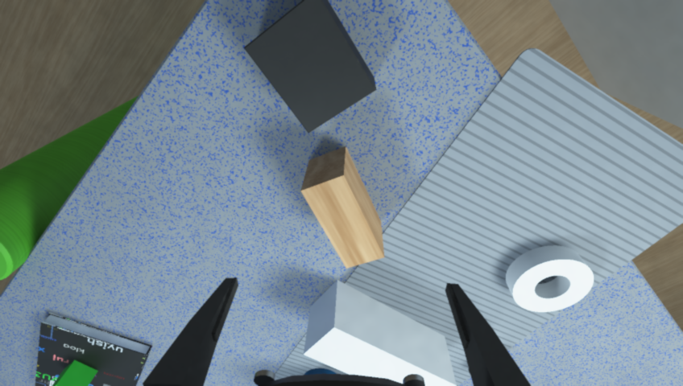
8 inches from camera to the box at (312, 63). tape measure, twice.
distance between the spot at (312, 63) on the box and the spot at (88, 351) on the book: 18 inches.
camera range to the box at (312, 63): 8 inches.
